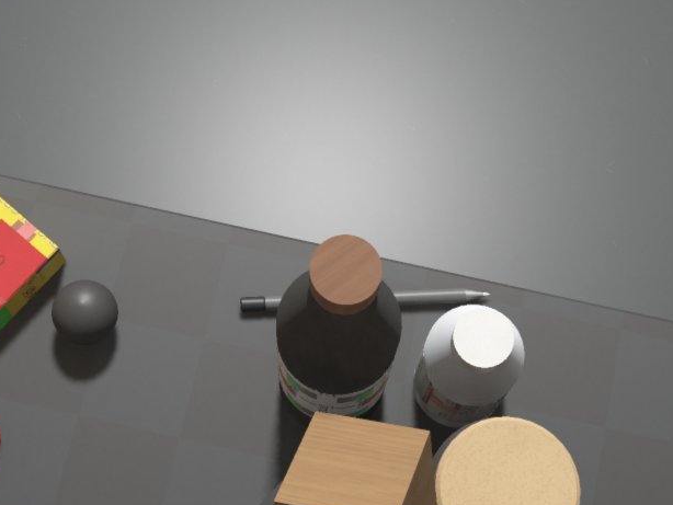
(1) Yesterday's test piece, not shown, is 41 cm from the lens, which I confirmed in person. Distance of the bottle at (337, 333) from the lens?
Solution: Maybe 61.2 cm.
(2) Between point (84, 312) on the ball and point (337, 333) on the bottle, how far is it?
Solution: I'd say 20.4 cm.
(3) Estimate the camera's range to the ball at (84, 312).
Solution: It's about 76.1 cm away.
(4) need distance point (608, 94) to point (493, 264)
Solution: Somewhere around 27.2 cm.
